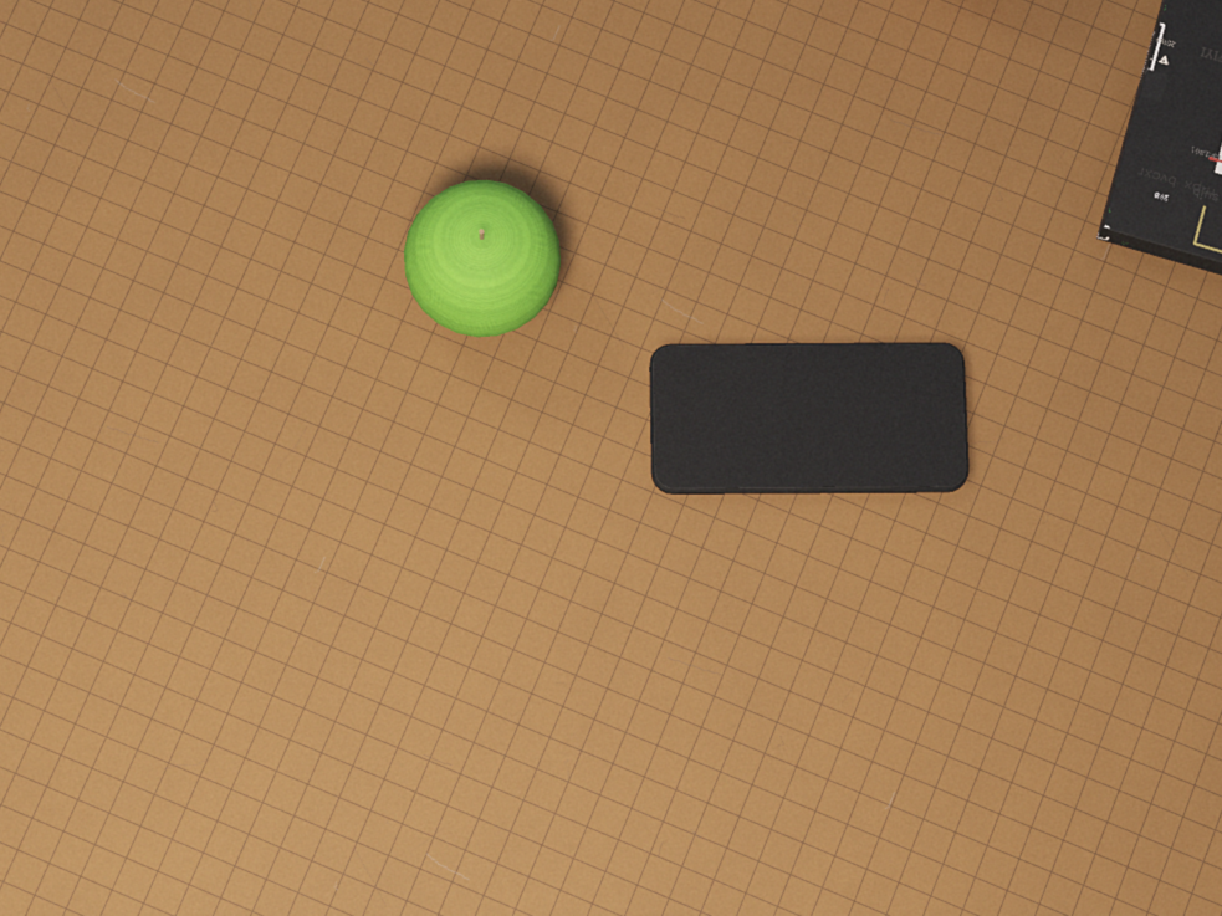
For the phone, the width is 0.08 m.
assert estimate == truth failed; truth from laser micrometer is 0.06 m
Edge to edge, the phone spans 0.06 m.
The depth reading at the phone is 1.31 m.
